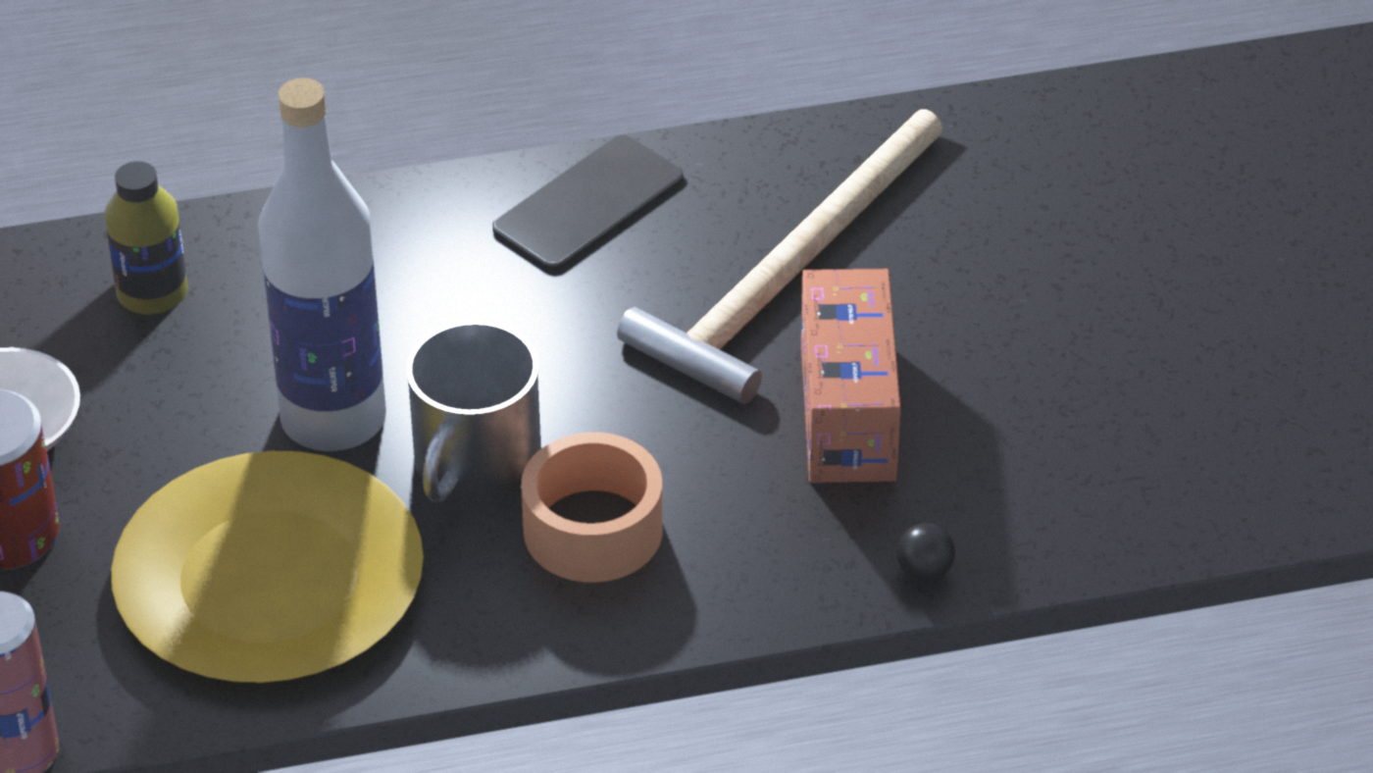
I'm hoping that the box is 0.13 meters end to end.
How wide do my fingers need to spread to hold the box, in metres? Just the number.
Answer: 0.07
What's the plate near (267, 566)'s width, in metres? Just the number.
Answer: 0.21
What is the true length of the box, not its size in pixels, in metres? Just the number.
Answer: 0.16
